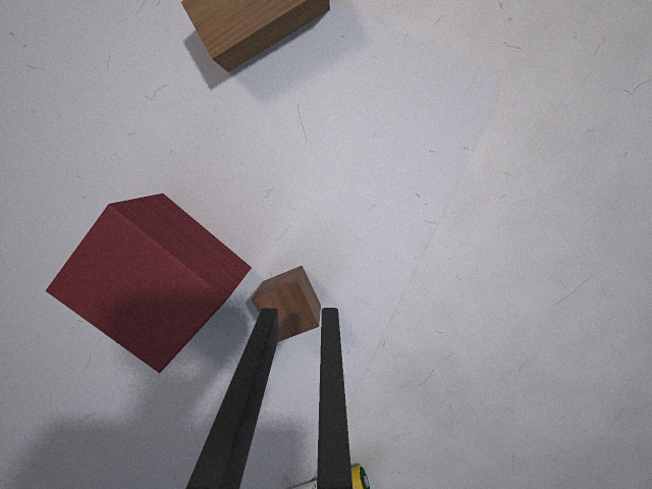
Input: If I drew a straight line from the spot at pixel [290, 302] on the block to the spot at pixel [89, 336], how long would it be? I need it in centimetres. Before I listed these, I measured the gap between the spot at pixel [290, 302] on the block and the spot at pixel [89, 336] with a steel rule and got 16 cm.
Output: I get 16 cm.
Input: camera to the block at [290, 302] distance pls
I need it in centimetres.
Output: It's 18.1 cm away.
